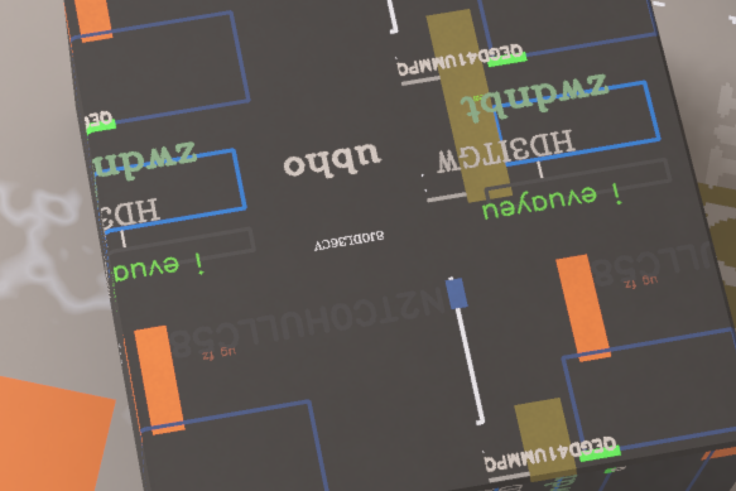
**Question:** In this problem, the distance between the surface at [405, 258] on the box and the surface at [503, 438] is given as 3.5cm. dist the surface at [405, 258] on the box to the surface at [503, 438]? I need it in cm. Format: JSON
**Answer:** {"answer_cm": 3.5}

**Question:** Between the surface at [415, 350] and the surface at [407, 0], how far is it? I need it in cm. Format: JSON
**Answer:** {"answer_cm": 6.4}

